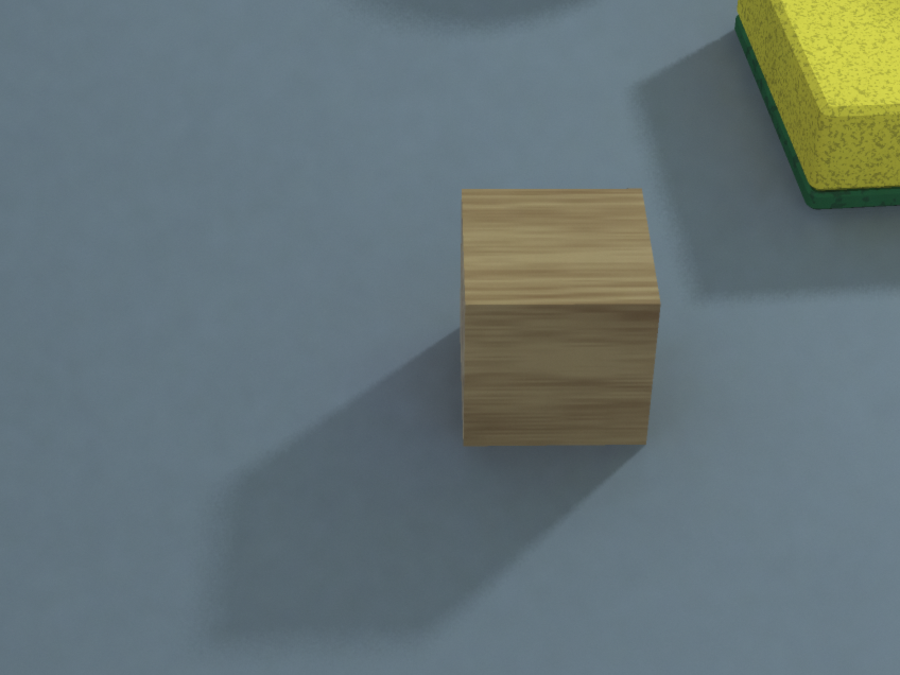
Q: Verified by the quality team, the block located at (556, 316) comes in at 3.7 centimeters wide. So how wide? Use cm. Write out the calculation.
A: Real span ~ 3.7 cm, as given
Answer: 3.7 cm
